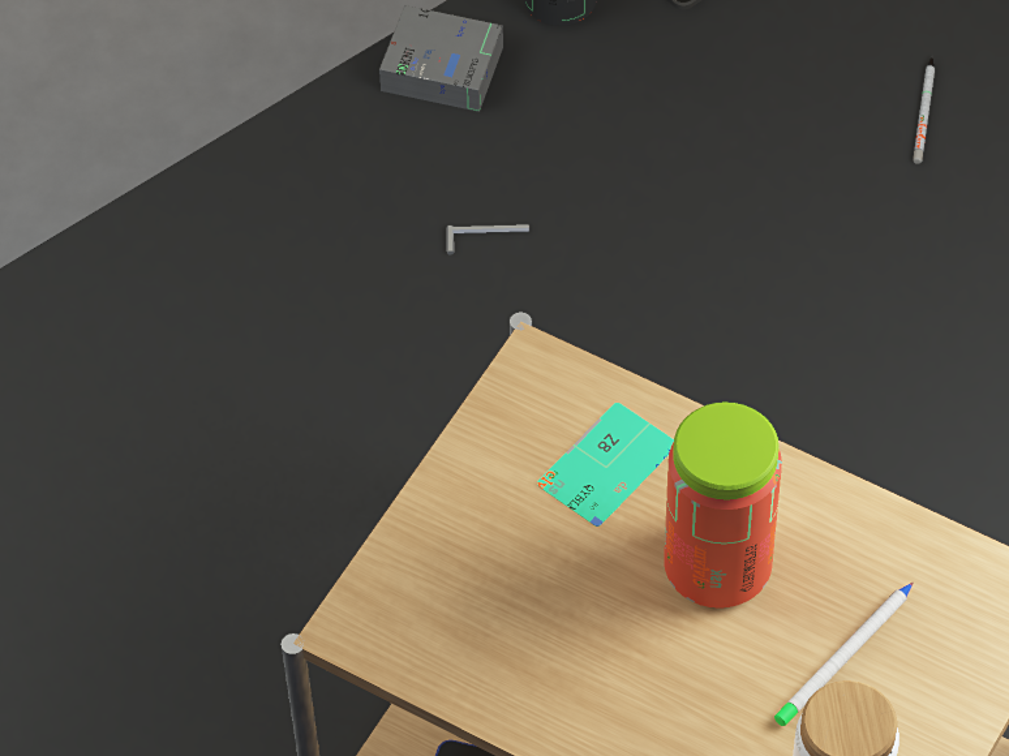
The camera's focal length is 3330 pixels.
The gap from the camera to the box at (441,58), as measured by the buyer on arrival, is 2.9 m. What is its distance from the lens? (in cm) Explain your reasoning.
Depth ~ 290.0 cm, as given
So the depth is 290.0 cm.
